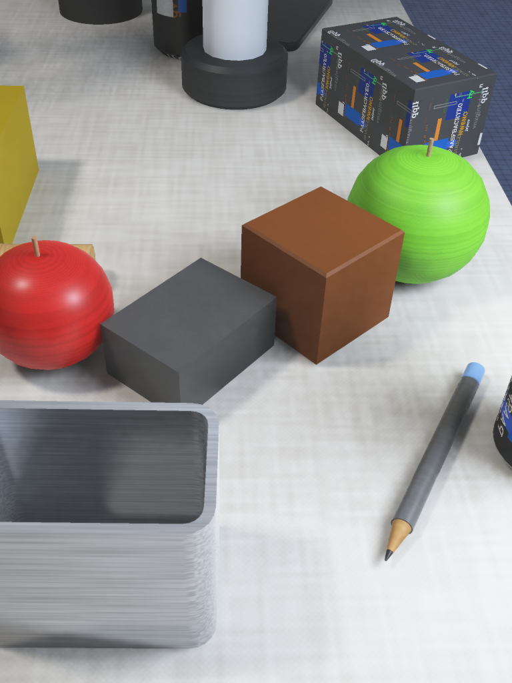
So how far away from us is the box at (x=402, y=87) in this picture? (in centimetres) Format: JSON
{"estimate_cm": 52.3}

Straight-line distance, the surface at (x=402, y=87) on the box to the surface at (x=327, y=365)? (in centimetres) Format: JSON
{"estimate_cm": 23.4}

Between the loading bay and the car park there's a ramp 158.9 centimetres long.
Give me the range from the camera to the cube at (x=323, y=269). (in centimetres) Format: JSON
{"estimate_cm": 36.2}

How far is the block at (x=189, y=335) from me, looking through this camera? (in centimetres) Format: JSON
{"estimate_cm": 36.4}

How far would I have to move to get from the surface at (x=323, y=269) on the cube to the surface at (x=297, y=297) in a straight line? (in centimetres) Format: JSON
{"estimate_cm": 2.7}

